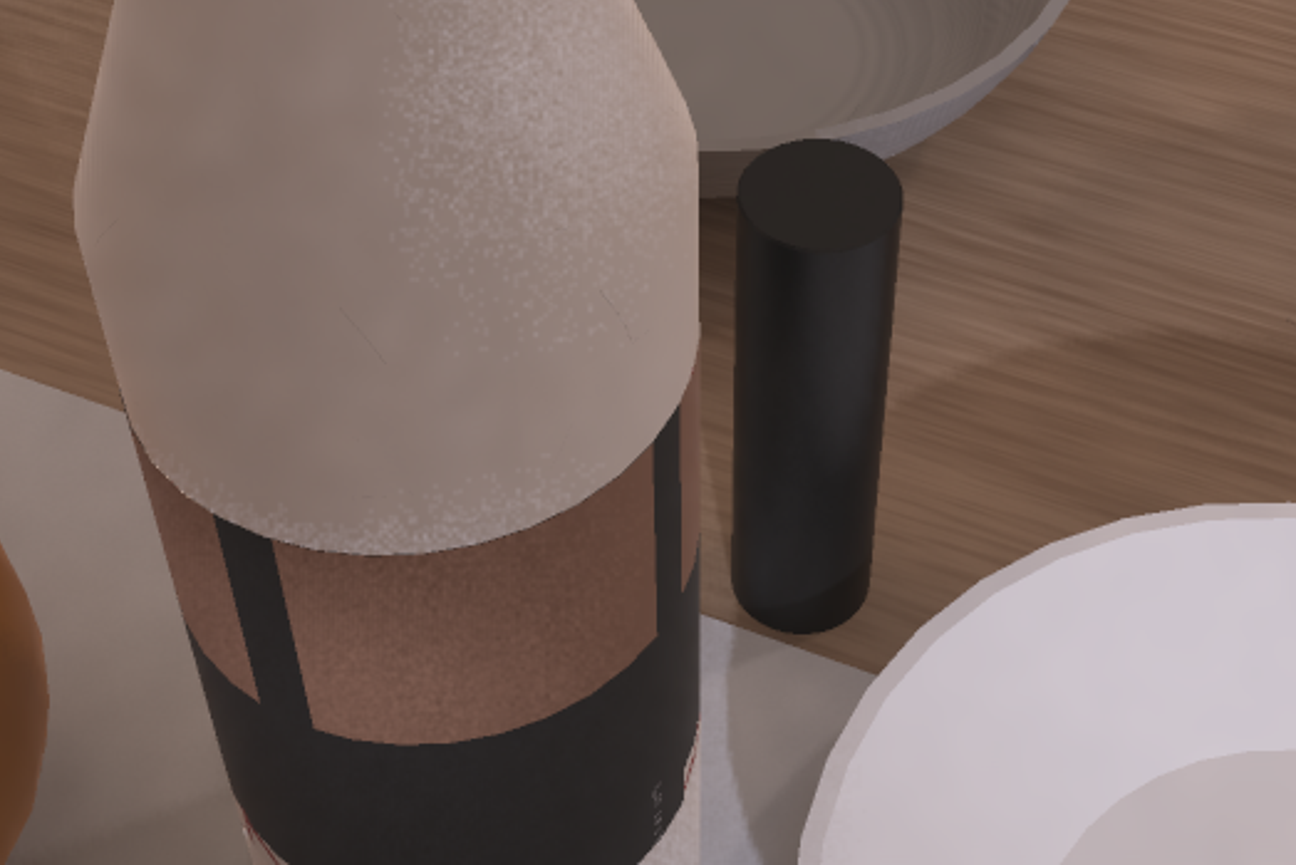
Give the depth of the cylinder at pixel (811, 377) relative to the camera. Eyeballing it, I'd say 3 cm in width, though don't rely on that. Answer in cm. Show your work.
True span ~ 2.1 cm
Endpoints: (733, 385), (884, 387)
Span in pixels = sqrt((884 - 733)**2 + (387 - 385)**2) = 151 px
Focal length ~ 2230 px
Depth = focal length * true span / span in pixels = 2230 * 2.1 / 151 = 31.0 cm
